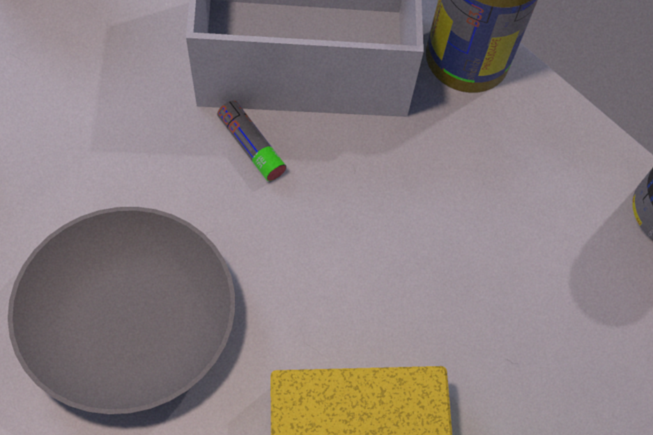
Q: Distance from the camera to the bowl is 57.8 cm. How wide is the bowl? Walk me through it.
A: Distance from the camera = 57.8 cm, as given
Opposite edges: (8, 310), (234, 310)
Size in the image = 234 - 8 = 226 px
Focal length: about 890 px
Actual size = distance from the camera * size in the image / focal length = 57.8 * 226 / 890 = 14.7 cm
